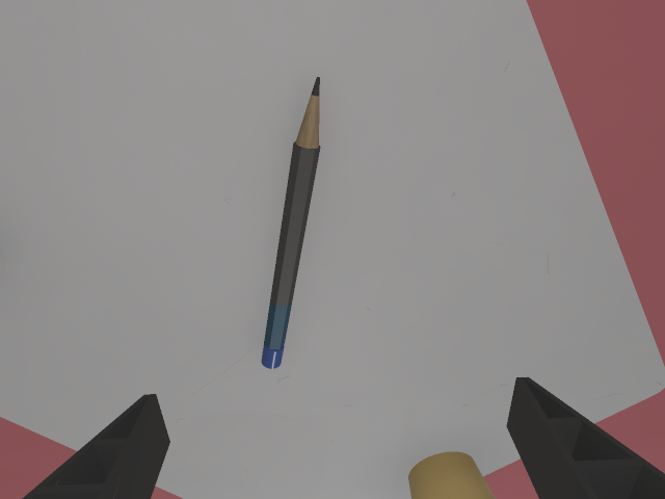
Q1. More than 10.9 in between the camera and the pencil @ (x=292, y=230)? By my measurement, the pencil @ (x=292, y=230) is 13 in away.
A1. yep

